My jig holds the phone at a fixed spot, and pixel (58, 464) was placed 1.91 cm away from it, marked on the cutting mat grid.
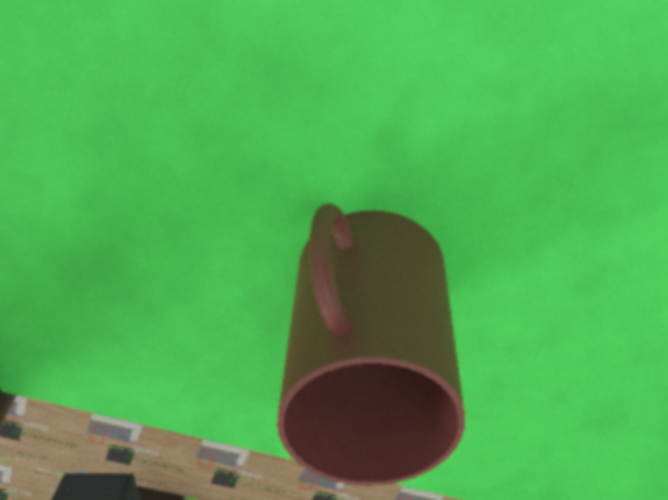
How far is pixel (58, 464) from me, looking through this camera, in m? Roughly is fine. I think there's been a mix-up: it looks like 1.91 m, not 1.91 cm.
